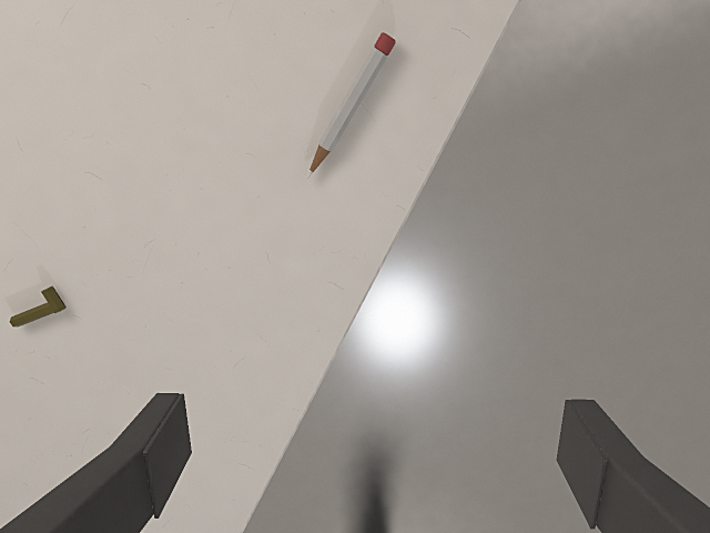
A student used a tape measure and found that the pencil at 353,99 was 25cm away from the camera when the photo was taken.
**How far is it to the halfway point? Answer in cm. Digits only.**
12.5

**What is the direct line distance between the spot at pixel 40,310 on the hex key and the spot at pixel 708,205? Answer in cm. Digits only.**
109.6

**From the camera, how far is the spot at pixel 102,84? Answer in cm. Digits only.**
26.2

